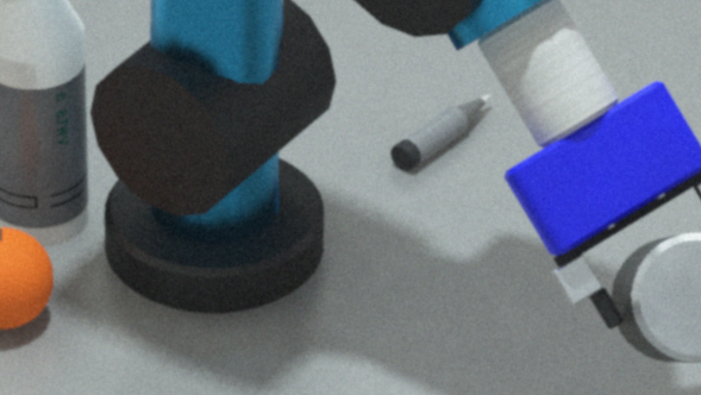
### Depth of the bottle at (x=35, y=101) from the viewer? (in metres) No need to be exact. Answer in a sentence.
I'd say 3 m.

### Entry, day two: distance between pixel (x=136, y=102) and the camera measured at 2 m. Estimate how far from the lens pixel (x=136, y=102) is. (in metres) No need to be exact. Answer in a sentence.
The answer is 2 m.

